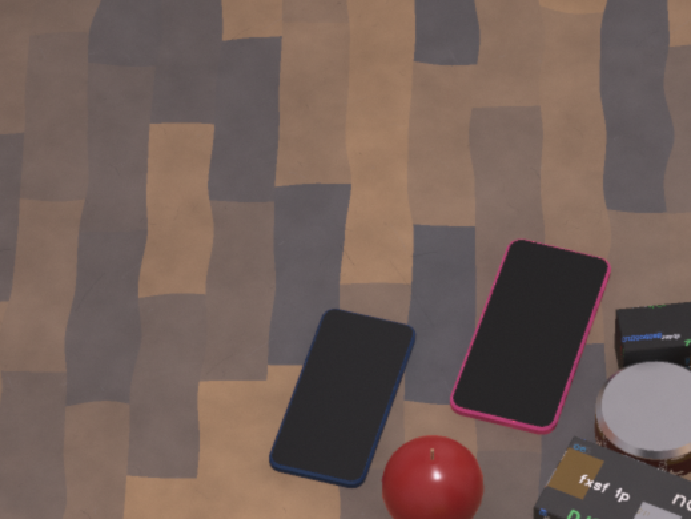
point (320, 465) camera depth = 2.86m.
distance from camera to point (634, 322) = 2.88m.
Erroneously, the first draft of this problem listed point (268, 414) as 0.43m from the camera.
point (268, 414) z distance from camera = 2.9m.
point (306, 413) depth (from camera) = 2.89m.
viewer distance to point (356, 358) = 2.91m.
